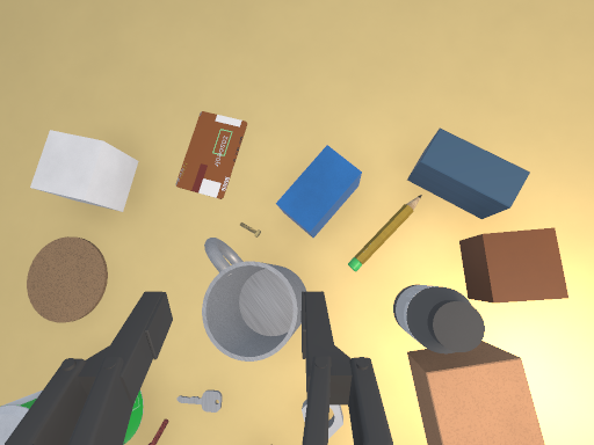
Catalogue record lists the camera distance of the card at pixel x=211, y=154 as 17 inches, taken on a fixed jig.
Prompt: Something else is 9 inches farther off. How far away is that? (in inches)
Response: 26 inches

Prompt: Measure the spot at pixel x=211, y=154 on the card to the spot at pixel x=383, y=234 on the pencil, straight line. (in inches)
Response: 9 inches

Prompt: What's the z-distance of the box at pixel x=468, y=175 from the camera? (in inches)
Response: 12.9 inches

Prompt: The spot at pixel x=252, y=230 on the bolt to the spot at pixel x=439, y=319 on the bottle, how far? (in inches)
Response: 8.9 inches

